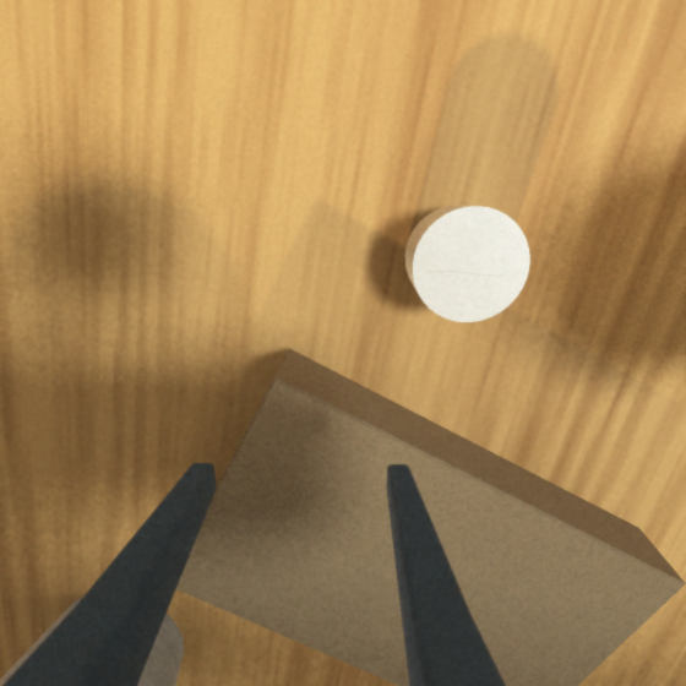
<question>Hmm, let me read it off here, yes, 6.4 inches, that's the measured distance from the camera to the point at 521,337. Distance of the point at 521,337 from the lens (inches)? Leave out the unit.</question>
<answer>6.4</answer>
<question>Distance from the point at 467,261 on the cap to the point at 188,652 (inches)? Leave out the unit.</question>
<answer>9.3</answer>
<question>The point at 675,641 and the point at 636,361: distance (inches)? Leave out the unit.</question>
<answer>5.8</answer>
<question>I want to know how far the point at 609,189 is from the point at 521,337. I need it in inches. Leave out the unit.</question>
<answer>2.2</answer>
